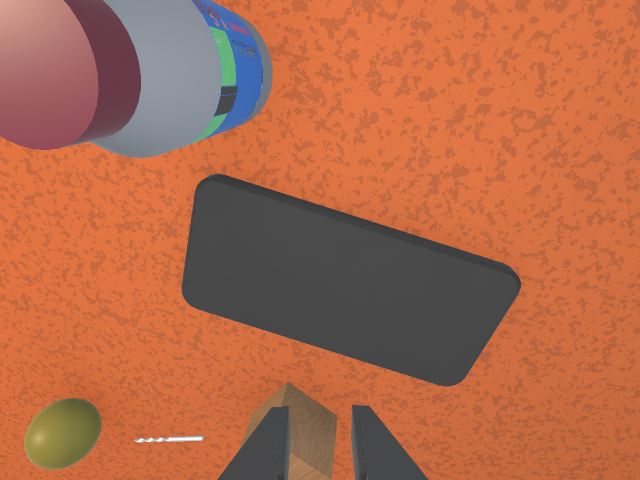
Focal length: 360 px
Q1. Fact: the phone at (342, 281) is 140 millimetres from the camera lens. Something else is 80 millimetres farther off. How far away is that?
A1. 220 millimetres.

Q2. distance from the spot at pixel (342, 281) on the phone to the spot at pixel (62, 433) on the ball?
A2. 155 millimetres.

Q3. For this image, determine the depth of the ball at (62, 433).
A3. 172 millimetres.

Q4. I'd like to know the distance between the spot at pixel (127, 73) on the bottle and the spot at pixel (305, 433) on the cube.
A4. 152 millimetres.

